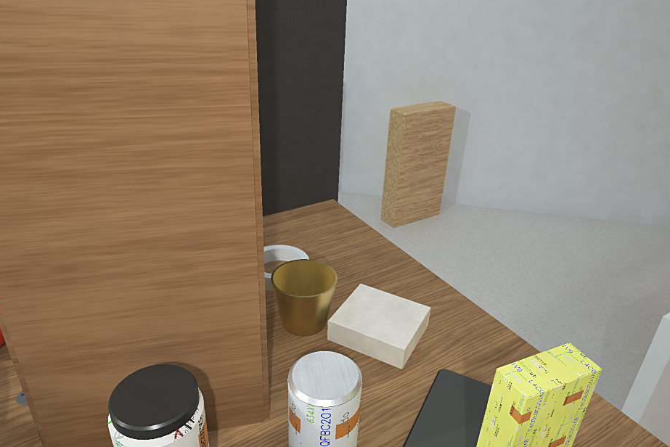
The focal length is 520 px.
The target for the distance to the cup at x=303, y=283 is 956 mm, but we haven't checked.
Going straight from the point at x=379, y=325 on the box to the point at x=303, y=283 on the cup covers 134 mm.
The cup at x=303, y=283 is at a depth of 762 mm.
